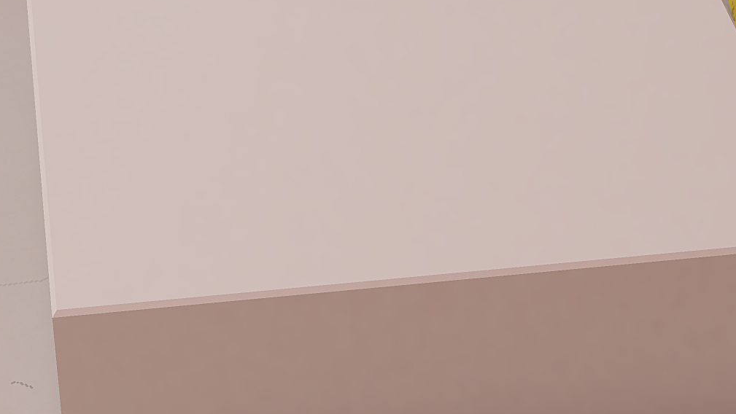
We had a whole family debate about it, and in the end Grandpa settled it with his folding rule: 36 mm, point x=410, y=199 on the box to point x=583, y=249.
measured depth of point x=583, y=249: 428 mm
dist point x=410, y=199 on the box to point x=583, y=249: 36 mm
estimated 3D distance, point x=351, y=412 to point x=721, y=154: 92 mm
